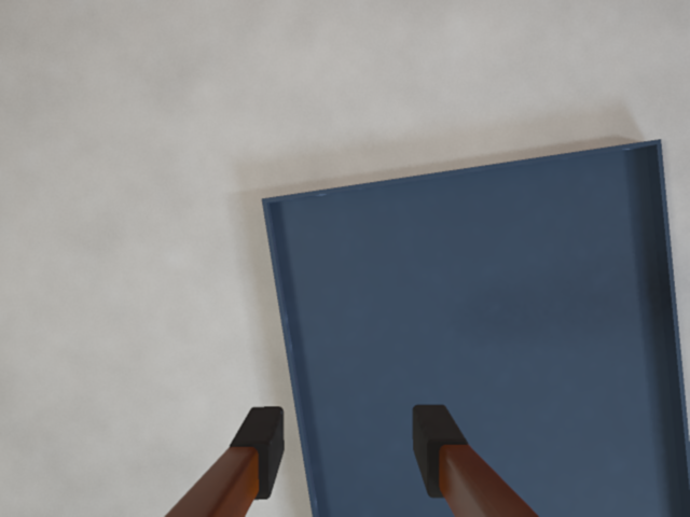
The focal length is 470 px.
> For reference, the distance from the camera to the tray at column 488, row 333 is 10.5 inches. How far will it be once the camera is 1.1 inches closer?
That would be 9.4 inches.
